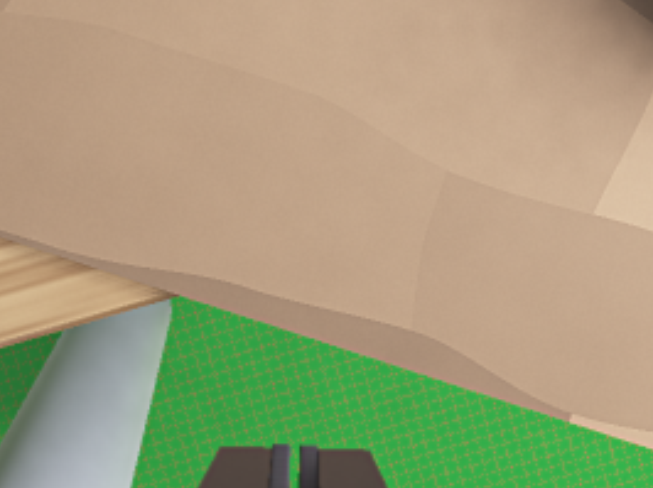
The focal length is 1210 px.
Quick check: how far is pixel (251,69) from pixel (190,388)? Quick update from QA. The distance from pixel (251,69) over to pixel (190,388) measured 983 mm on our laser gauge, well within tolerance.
The segment joining pixel (251,69) and pixel (190,388) has a length of 983 mm.
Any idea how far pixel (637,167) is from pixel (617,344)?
The distance from pixel (637,167) to pixel (617,344) is 44 mm.
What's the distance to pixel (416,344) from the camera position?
The camera is separated from pixel (416,344) by 298 mm.
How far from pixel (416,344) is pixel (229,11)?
Between pixel (229,11) and pixel (416,344), the distance is 93 mm.
